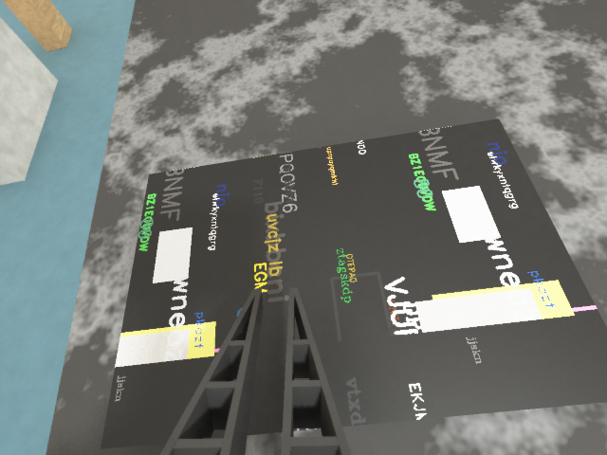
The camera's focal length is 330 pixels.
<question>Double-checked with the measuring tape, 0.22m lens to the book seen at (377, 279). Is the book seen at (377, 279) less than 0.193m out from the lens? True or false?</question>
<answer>false</answer>
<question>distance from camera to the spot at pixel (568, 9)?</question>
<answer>That's 0.371m.</answer>
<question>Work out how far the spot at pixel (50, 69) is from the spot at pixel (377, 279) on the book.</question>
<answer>It comes to 3.449m.</answer>
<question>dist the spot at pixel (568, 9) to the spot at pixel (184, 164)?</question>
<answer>0.453m</answer>
